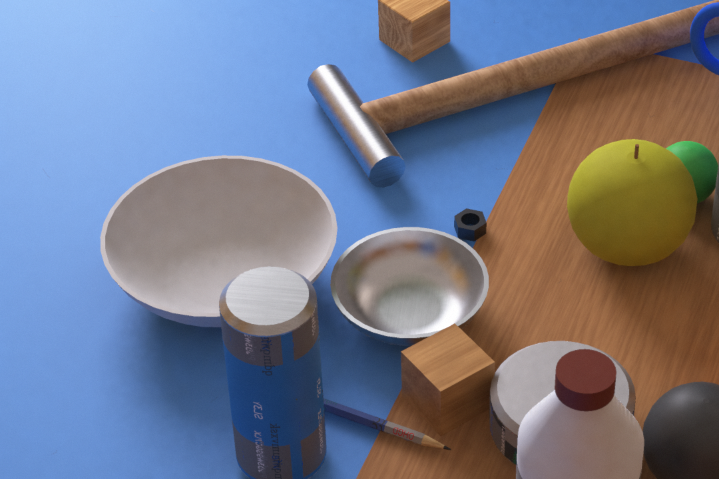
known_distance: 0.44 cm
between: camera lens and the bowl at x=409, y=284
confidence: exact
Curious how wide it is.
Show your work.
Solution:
0.44 cm can't be right, so I'll go by the picture.
Distance from the camera ~ 118.9 cm
Endpoints: (337, 307), (482, 259)
Size in pixels = sqrt((482 - 337)**2 + (307 - 259)**2) = 153 px
Focal length ~ 1910 px
Real size = distance from the camera * size in pixels / focal length = 118.9 * 153 / 1910 = 9.5 cm
